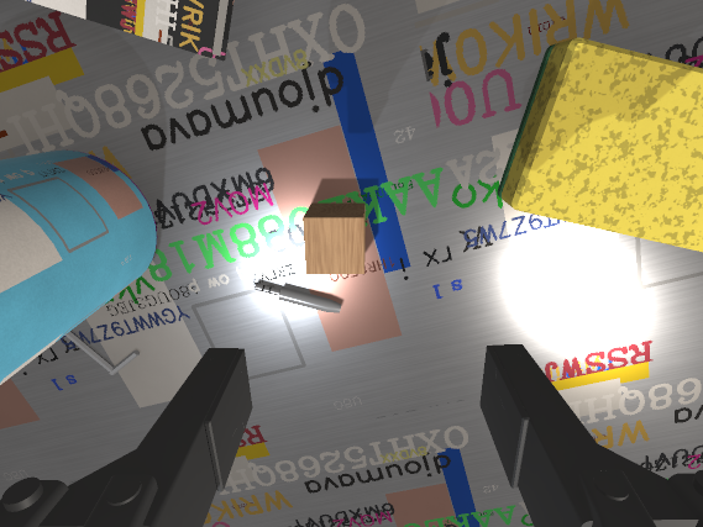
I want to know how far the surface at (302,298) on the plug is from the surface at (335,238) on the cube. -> About 0.05 m.
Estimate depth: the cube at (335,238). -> About 0.187 m.
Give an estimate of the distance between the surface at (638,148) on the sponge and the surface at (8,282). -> About 0.232 m.
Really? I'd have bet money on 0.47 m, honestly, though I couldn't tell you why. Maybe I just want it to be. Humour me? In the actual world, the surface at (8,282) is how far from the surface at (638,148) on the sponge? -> About 0.232 m.
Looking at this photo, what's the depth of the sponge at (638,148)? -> About 0.167 m.
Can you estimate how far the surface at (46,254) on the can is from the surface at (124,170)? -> About 0.077 m.
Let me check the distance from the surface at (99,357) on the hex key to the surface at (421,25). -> About 0.249 m.
